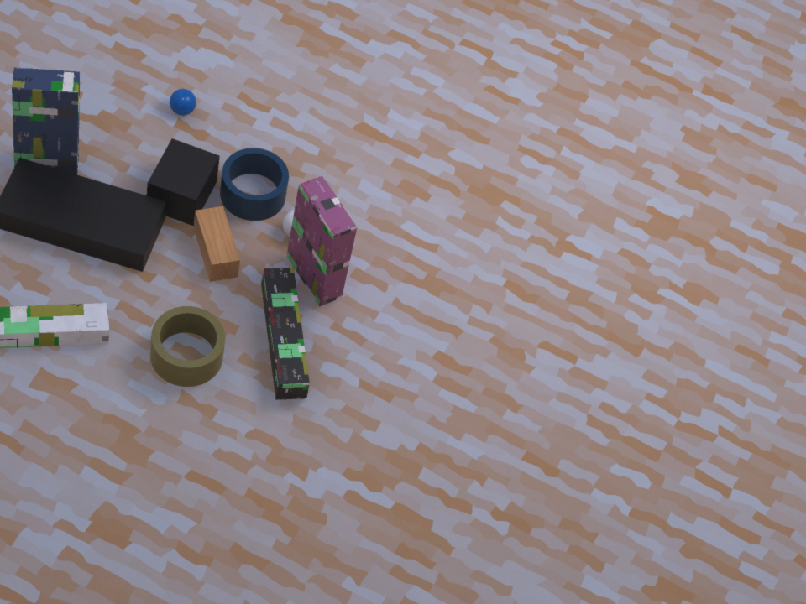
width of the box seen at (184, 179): 8 cm
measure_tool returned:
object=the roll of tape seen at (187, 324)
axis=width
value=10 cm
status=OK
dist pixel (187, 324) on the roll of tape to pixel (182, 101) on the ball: 40 cm
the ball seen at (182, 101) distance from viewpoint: 288 cm
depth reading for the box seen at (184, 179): 276 cm
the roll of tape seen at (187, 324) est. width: 10 cm
